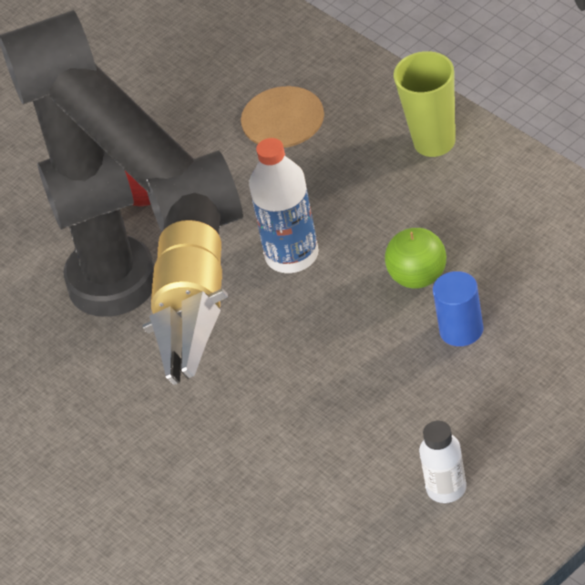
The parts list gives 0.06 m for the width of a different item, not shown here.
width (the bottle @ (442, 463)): 0.04 m
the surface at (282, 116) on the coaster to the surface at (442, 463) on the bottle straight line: 0.63 m
